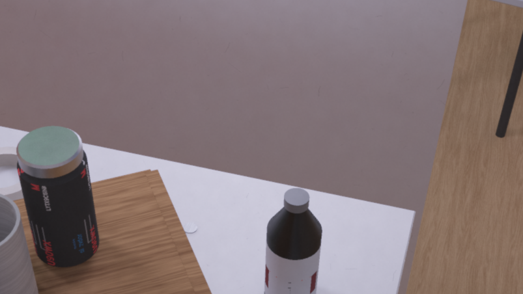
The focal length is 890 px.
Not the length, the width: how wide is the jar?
Somewhere near 5.9 cm.
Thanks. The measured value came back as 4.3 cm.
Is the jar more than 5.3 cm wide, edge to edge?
No
